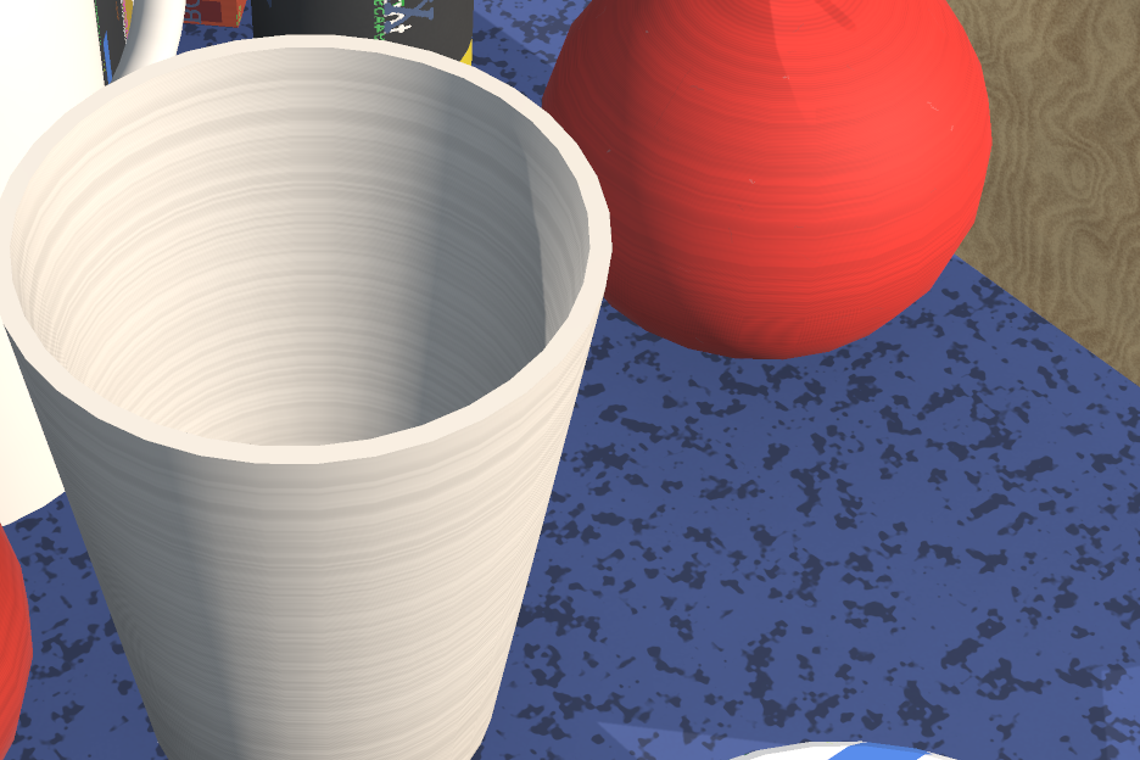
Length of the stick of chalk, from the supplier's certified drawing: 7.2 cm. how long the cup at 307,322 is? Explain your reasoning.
Depth ≈ 35.8 cm
Edges: (223, 43), (481, 740)
Size in the image = √((481 - 223)² + (740 - 43)²) = 743 px
Focal length ≈ 2300 px
Actual size = depth × size in the image / focal length = 35.8 × 743 / 2300 = 11.6 cm
